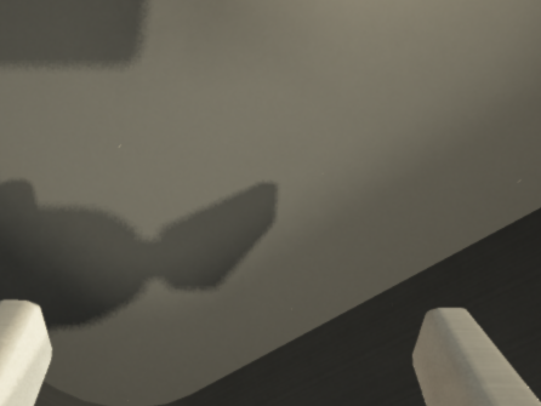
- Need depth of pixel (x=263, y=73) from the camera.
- Approximately 157 mm.
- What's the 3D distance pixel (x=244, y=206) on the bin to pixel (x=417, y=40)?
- Close to 78 mm.
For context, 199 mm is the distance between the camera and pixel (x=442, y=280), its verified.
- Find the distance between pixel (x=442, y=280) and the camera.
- 199 mm, as you mentioned.
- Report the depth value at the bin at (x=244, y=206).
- 183 mm from the camera.
